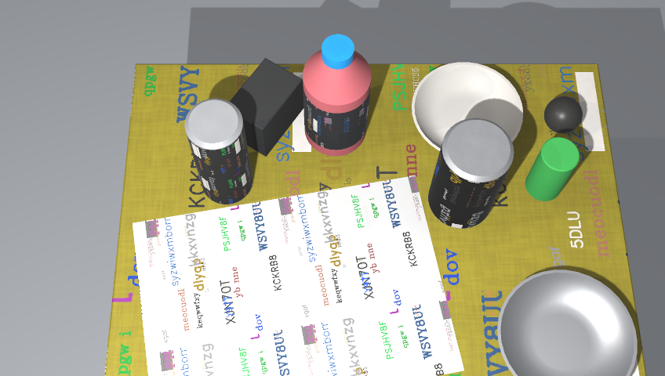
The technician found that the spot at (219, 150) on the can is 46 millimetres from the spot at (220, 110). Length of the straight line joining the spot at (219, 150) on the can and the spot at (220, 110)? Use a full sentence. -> The segment joining the spot at (219, 150) on the can and the spot at (220, 110) has a length of 46 millimetres.
